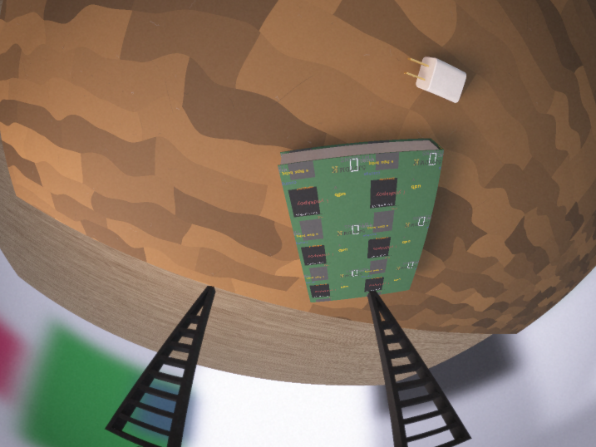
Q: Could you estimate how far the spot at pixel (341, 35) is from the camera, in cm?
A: 14.4
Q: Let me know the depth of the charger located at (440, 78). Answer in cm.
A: 13.8
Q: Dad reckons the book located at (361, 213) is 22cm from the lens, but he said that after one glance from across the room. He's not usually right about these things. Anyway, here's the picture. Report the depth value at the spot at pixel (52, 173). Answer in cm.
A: 21.3
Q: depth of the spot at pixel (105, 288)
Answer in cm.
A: 192.9
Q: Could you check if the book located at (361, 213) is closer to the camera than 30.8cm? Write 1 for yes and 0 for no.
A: 1
